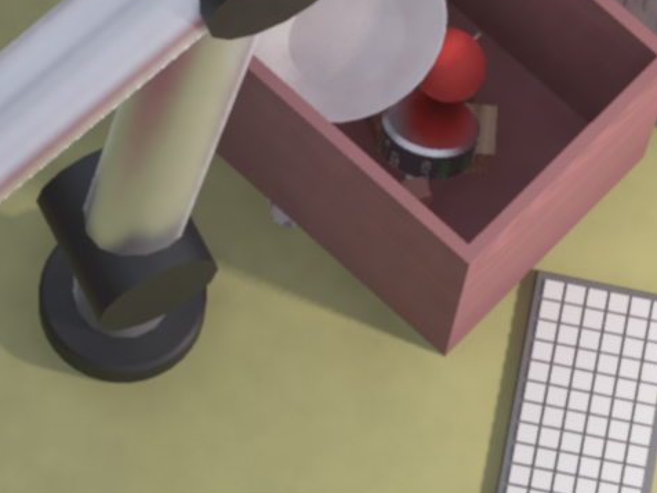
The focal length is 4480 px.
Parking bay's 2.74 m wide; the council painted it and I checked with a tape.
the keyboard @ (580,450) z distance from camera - 3.8 m.
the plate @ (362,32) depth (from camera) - 3.82 m.
